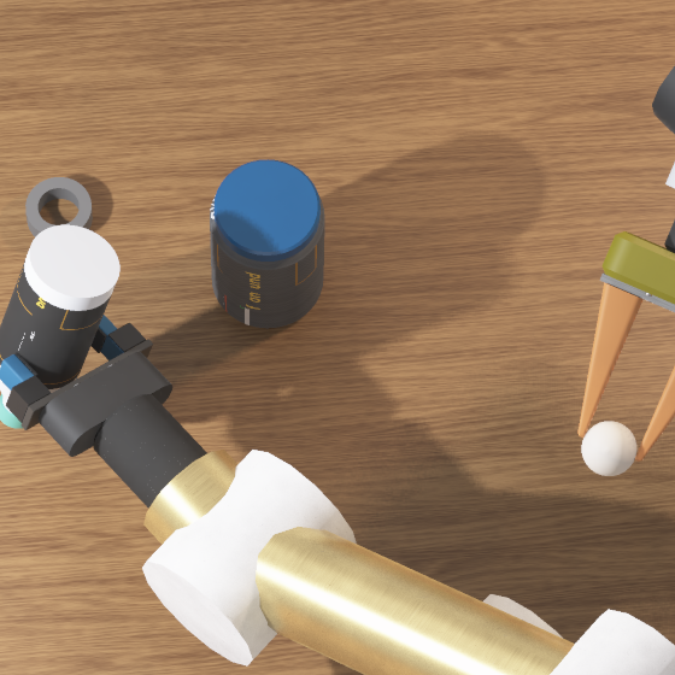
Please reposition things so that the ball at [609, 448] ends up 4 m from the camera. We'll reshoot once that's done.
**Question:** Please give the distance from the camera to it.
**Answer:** about 3.15 m

